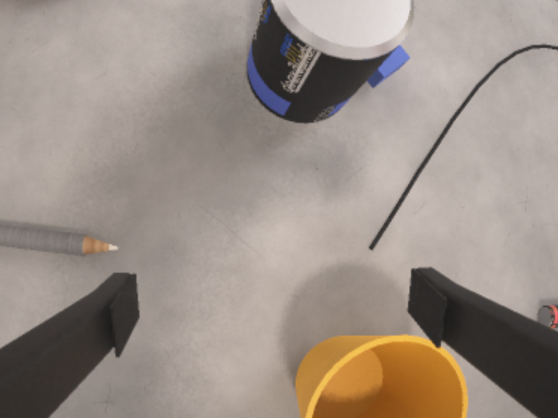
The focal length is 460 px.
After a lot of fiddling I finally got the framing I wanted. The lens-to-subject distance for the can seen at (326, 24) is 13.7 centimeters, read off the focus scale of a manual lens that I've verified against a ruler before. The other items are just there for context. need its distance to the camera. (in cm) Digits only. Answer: 13.7
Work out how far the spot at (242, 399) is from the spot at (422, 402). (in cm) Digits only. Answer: 7.9
